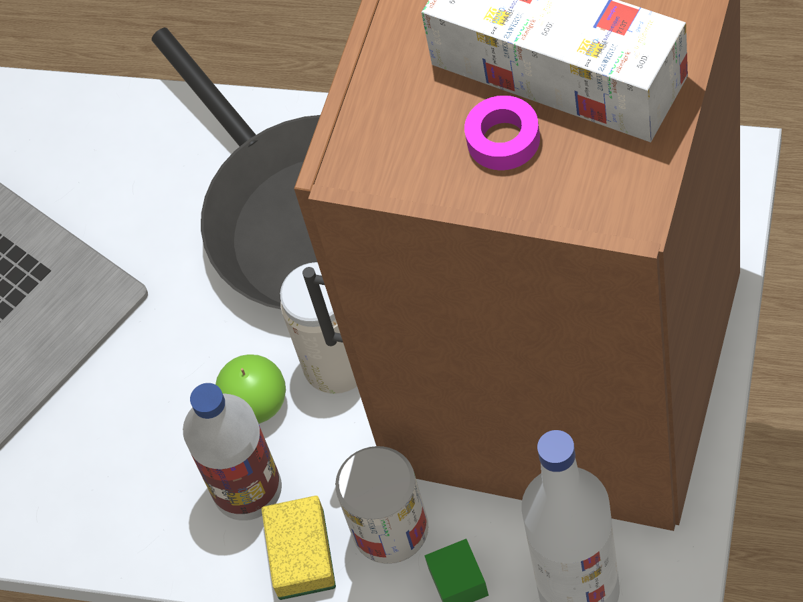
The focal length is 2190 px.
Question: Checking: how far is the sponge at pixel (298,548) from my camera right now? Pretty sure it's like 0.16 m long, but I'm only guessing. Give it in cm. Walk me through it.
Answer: Physical size: about 9.1 cm
Edges: (290, 501), (305, 594)
Apparent size = sqrt((305 - 290)^2 + (594 - 501)^2) = 94 px
Distance from the camera = focal length * physical size / apparent size = 2190 * 9.1 / 94 = 212.0 cm
